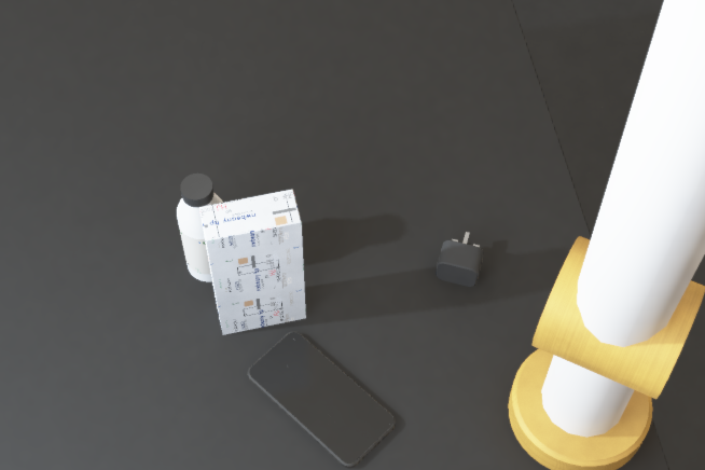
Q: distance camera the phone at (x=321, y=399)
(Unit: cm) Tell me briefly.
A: Estimated at 113 centimeters.
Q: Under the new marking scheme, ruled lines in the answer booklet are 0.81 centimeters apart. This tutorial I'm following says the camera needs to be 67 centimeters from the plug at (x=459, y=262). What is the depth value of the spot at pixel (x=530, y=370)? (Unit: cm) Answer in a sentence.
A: Its depth is about 112 centimeters.
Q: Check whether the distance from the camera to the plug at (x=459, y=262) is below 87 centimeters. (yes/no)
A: no
